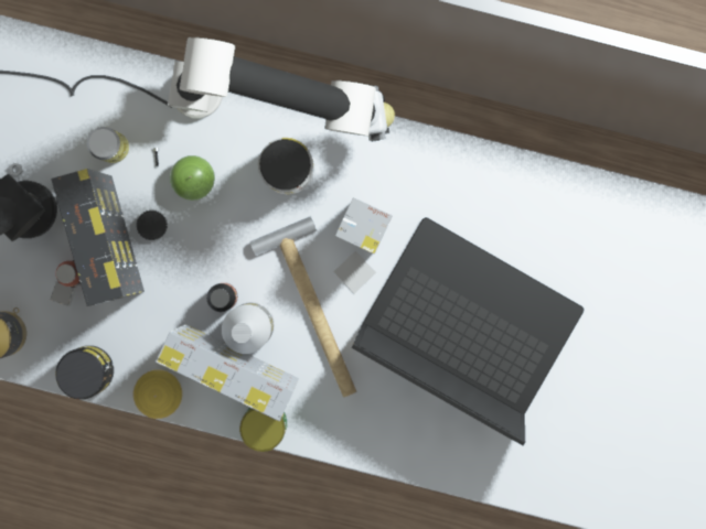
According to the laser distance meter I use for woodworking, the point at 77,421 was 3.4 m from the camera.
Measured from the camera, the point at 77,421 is 3.4 m away.
